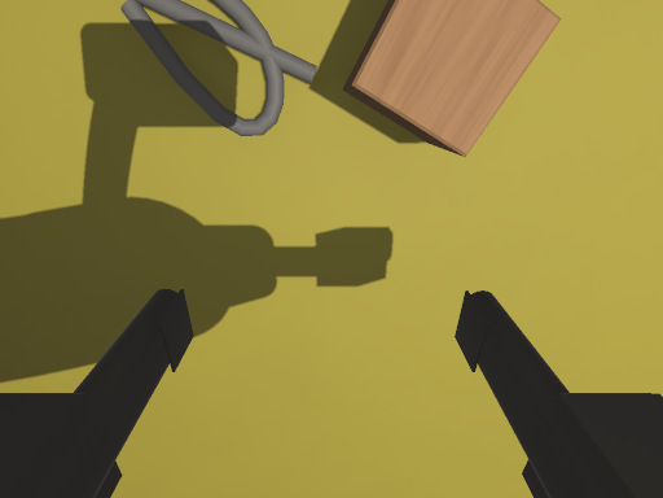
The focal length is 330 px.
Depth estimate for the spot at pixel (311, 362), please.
Roughly 18.6 centimeters
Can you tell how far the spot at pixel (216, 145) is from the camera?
Roughly 13.8 centimeters
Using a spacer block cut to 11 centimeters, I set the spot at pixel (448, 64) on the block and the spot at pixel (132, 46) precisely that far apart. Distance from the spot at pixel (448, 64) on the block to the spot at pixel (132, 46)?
11 centimeters
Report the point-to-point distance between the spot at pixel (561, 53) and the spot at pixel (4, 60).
Roughly 20.5 centimeters
